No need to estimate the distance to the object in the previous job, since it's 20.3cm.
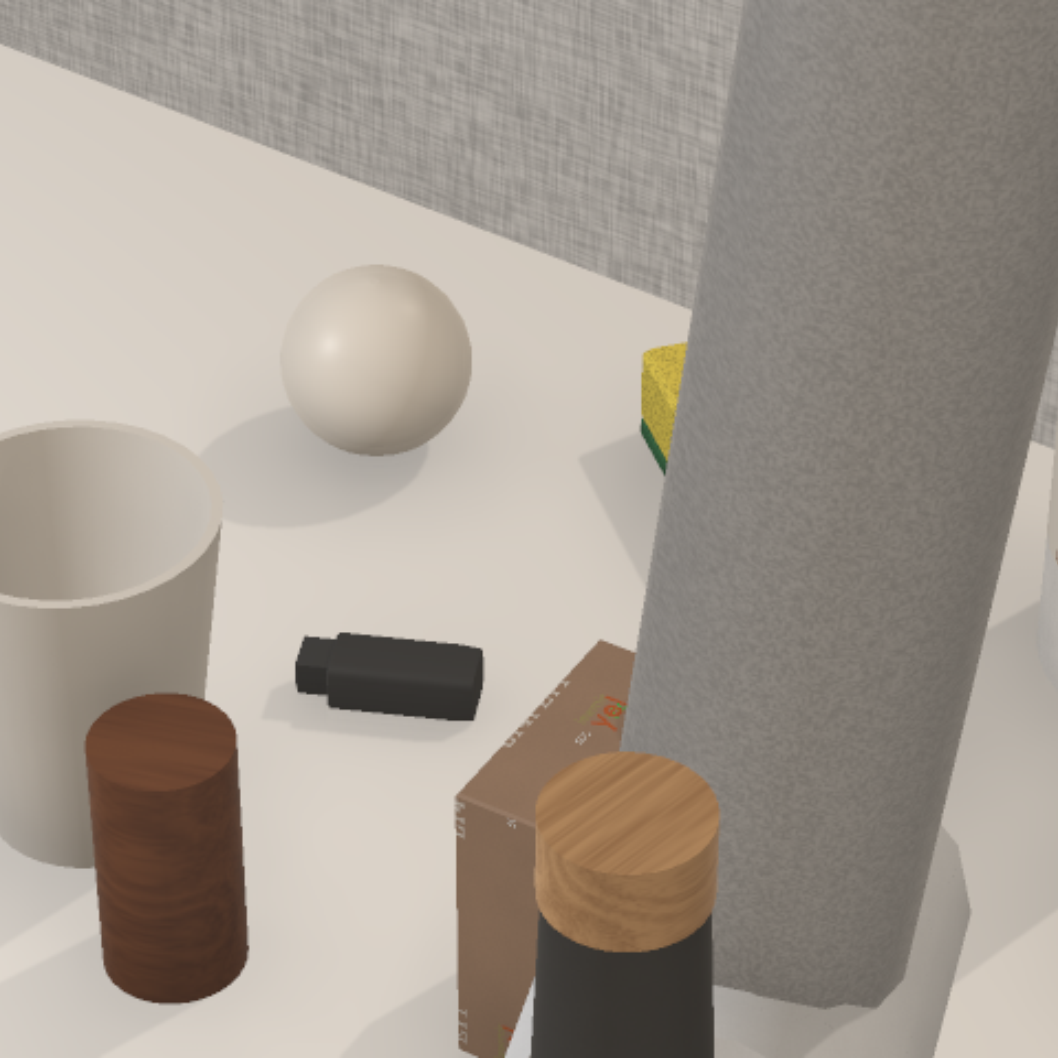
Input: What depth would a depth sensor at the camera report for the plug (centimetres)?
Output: 114.8cm
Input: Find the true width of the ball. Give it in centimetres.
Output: 5.5cm
